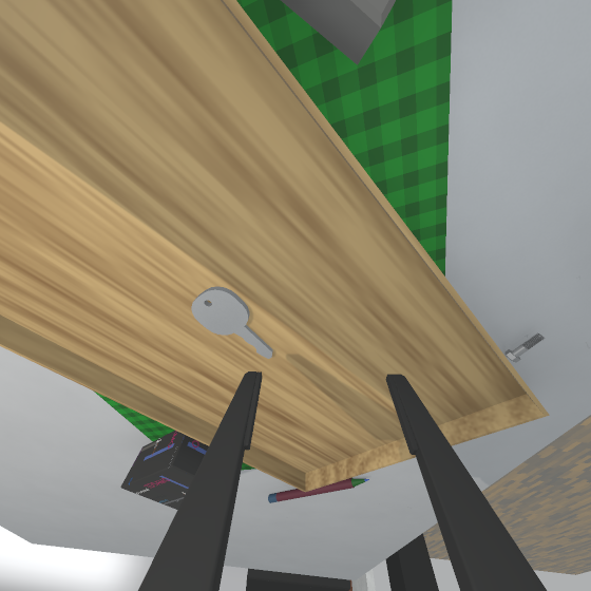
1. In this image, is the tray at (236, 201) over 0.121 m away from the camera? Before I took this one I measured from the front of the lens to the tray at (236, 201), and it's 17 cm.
yes
